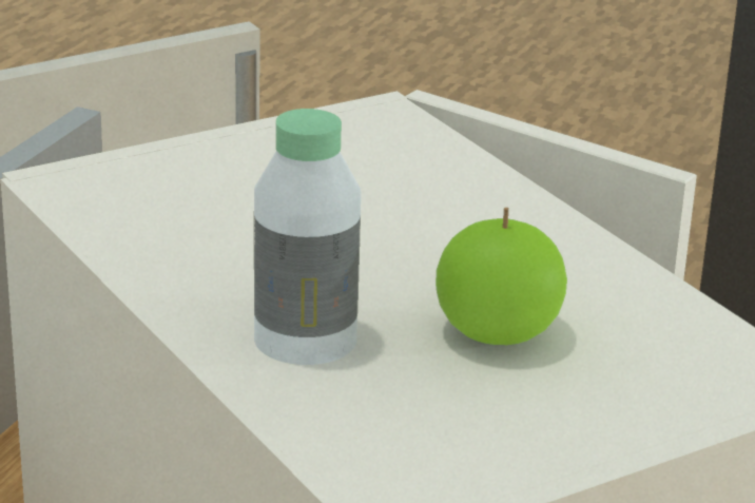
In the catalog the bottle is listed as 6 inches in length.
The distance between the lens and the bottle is 43 inches.
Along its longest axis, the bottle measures 6 inches.
